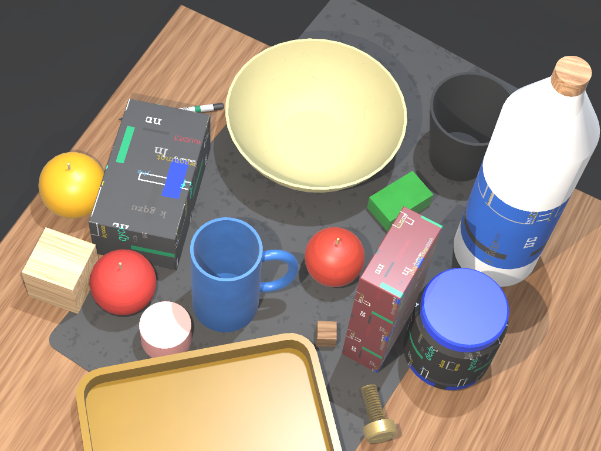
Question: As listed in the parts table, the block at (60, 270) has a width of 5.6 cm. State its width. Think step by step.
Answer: Physical size ≈ 5.6 cm (your figure)
There's nothing to calculate: the width is 5.6 cm.
